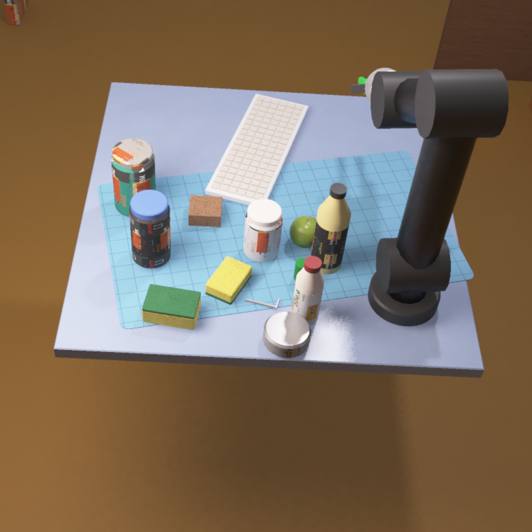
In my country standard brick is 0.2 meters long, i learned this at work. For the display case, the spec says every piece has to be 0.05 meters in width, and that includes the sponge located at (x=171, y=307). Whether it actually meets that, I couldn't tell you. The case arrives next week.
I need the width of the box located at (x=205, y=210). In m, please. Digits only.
0.06
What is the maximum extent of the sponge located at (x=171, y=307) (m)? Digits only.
0.1
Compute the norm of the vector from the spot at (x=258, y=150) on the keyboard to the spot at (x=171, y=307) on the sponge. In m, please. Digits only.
0.5
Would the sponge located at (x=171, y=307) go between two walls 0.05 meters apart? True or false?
False.
